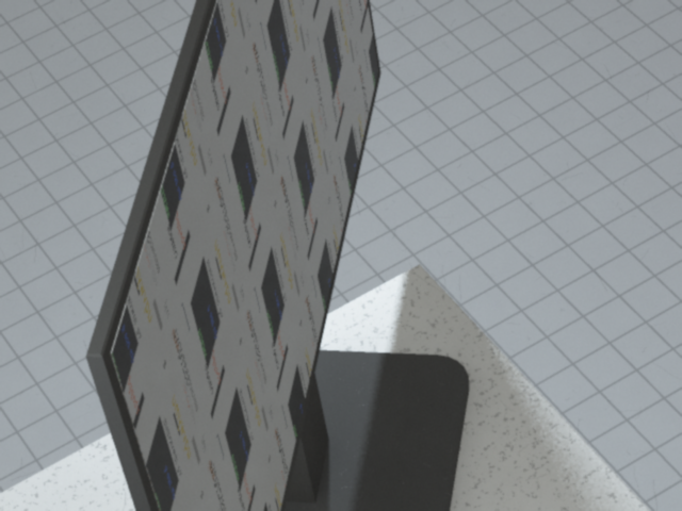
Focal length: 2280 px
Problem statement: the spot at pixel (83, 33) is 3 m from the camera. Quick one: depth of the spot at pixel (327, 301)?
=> 1.509 m from the camera.
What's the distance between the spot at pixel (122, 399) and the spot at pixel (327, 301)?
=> 0.455 m
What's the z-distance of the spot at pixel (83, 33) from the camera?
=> According to the information above, 3 m.
